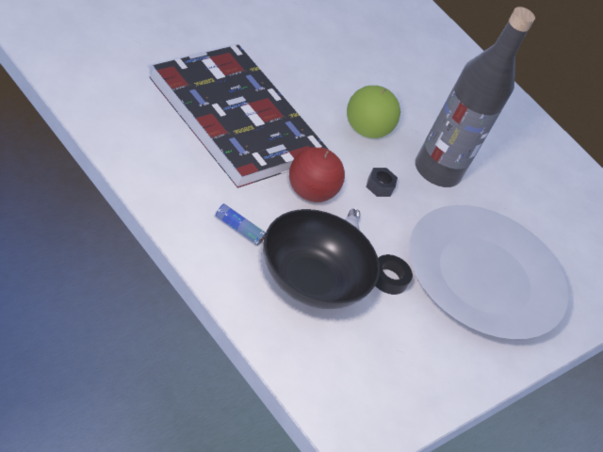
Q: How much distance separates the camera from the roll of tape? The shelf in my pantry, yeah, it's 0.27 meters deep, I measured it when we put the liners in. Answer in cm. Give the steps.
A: True span ~ 4.5 cm
Edges: (380, 273), (412, 276)
Apparent span = sqrt((412 - 380)**2 + (276 - 273)**2) = 32 px
Focal length ~ 1260 px
Distance from the camera = focal length * true span / apparent span = 1260 * 4.5 / 32 = 177.2 cm
